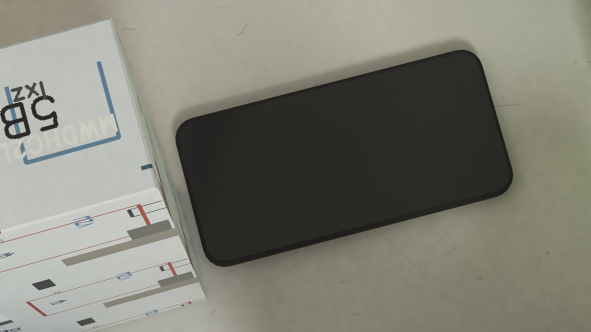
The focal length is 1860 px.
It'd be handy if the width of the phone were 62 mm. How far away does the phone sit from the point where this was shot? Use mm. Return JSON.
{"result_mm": 887}
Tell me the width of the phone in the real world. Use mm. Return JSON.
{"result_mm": 74}
